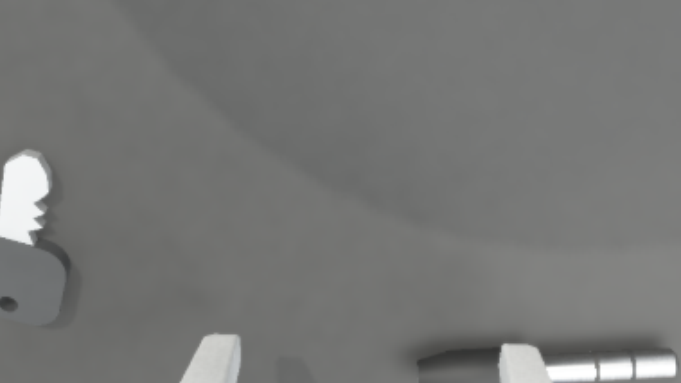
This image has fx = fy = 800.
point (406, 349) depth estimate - 172 millimetres
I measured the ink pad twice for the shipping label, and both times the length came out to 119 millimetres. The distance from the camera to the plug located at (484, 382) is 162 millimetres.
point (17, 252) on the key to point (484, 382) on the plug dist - 96 millimetres
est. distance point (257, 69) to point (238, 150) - 16 millimetres
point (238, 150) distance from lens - 147 millimetres
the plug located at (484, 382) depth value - 162 millimetres
